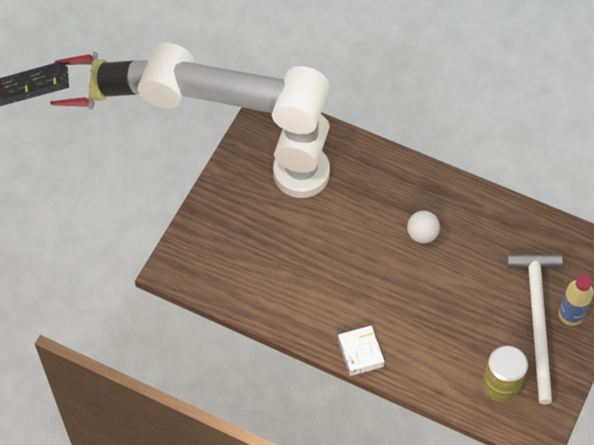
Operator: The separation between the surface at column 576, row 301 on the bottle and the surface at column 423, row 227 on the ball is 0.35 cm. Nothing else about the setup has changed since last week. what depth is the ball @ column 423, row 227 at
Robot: Roughly 2.94m from the viewpoint.
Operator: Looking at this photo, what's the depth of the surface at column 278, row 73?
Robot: 4.18m, roughly.
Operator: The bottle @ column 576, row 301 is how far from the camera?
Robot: 2.81m.
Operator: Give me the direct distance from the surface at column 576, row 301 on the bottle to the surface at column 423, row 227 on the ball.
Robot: 0.35 cm can't be right. It looks like about 0.35m.
